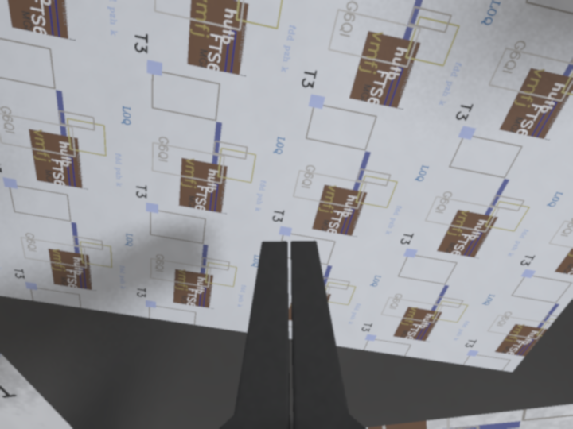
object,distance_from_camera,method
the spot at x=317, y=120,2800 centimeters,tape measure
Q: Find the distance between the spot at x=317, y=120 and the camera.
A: It looks closer to 14 centimeters, so I'd double-check that 2800 centimeters.
